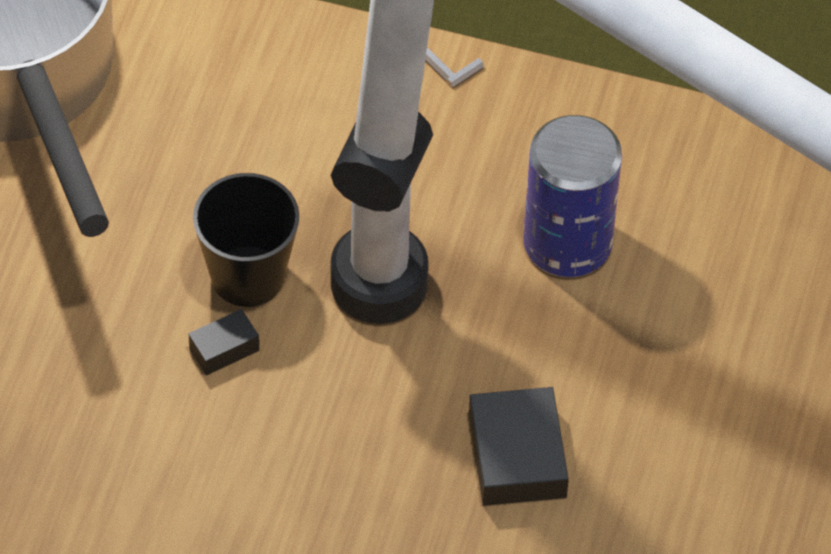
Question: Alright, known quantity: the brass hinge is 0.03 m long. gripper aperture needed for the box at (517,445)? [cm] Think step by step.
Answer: Depth ≈ 294.9 cm
Edges: (475, 452), (562, 439)
Size in pixels = √((562 − 475)² + (452 − 439)²) = 88 px
Focal length ≈ 4150 px
Physical size = depth × size in pixels ÷ focal length = 294.9 × 88 ÷ 4150 = 6.3 cm
